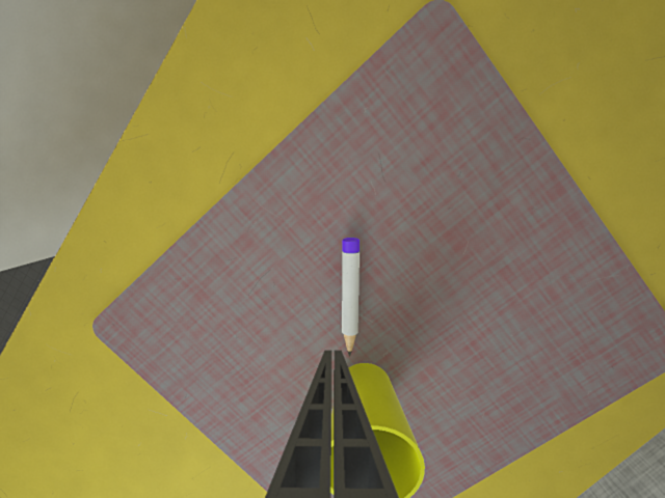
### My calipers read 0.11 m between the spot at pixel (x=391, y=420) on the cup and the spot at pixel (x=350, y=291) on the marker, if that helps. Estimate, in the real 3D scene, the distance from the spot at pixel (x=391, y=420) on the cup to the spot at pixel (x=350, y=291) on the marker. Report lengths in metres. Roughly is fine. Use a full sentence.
A straight line from the spot at pixel (x=391, y=420) on the cup to the spot at pixel (x=350, y=291) on the marker would be 0.11 m long.

